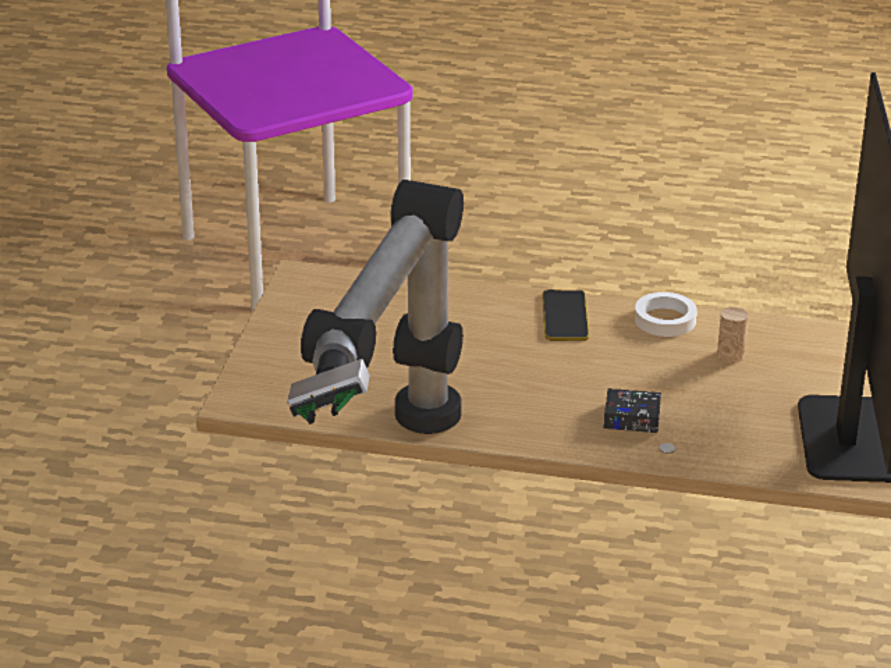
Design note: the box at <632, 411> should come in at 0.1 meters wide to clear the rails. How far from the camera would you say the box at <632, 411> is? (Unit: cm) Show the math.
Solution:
True size ≈ 8.2 cm
Opposite edges: (606, 408), (659, 412)
Size in the image = sqrt((659 - 606)^2 + (412 - 408)^2) = 53 px
Focal length ≈ 2070 px
Depth = focal length * true size / size in the image = 2070 * 8.2 / 53 = 320.3 cm
